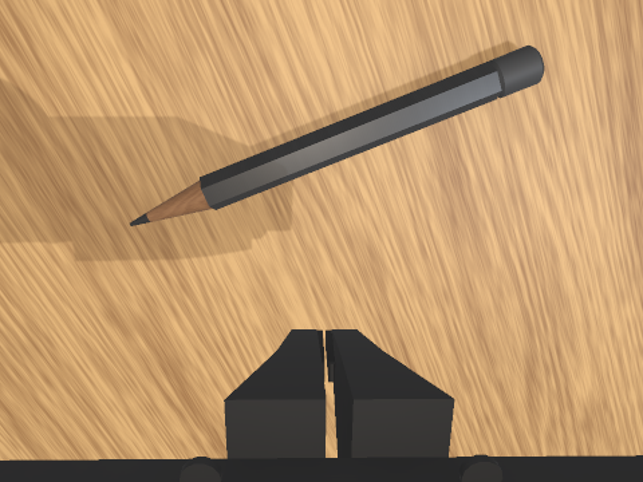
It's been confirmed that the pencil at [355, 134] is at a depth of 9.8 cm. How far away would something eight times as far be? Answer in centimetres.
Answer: 78.4
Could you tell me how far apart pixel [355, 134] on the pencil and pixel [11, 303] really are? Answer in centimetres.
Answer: 9.4
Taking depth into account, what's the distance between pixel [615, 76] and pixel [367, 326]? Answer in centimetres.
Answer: 8.3
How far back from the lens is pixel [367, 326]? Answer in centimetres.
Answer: 12.3
